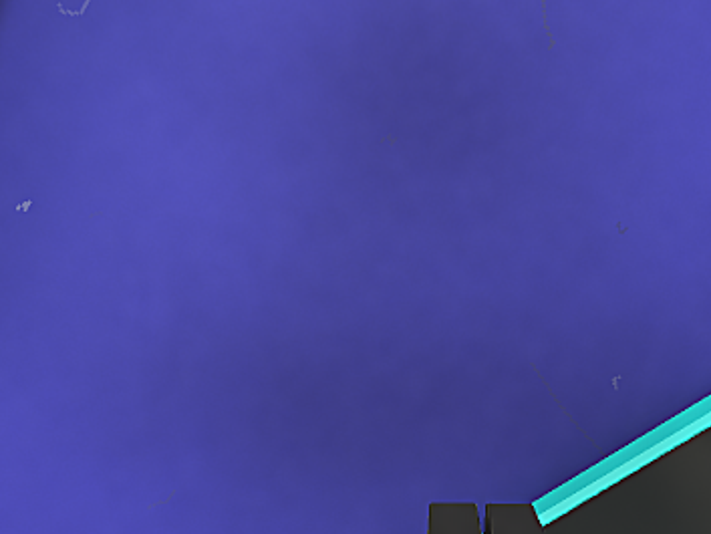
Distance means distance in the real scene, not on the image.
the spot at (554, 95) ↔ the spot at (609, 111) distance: 1cm
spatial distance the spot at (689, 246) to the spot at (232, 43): 10cm
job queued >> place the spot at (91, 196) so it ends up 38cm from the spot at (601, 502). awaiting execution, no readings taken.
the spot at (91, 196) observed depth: 14cm
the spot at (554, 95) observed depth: 13cm
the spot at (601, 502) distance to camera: 15cm
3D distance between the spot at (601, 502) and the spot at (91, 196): 13cm
